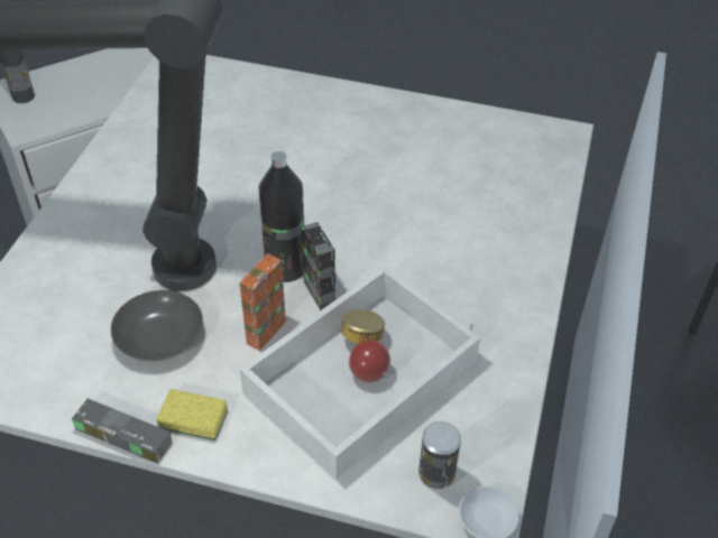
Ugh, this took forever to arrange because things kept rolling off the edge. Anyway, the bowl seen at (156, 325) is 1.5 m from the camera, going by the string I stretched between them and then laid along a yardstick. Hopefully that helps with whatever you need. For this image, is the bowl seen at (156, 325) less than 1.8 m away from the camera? Yes.
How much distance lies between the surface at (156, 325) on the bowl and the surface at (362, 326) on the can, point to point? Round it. Around 0.3 m.
